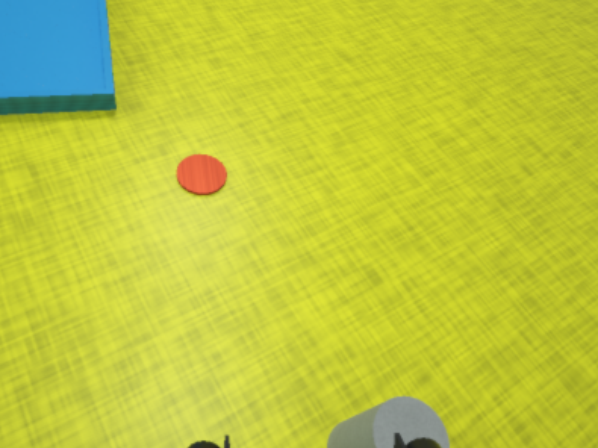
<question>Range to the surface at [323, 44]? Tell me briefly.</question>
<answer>The scene depth at the surface at [323, 44] is 0.303 metres.</answer>
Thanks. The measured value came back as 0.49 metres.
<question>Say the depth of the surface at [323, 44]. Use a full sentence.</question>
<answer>Seen from the camera, the surface at [323, 44] lies at a depth of 0.49 metres.</answer>
